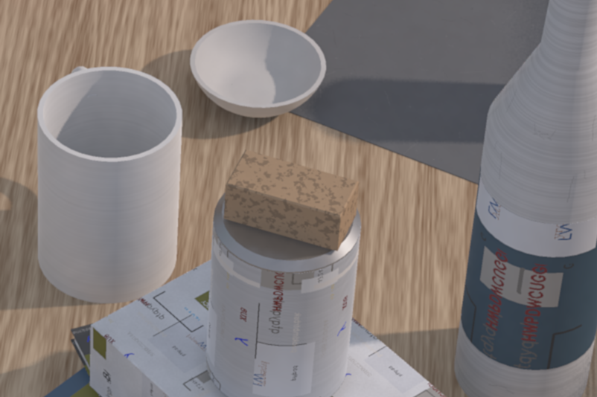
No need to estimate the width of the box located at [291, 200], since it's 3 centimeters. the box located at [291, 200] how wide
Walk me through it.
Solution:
True size = 3.0 cm (from the question)
So the width is 3.0 cm.
